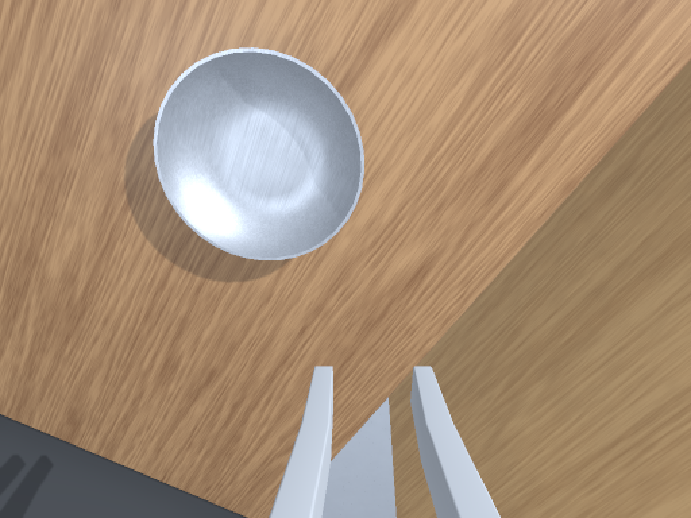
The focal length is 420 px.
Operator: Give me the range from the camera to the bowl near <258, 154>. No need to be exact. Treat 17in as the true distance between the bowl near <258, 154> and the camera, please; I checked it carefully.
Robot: 17in
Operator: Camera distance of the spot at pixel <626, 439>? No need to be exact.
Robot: ~21in
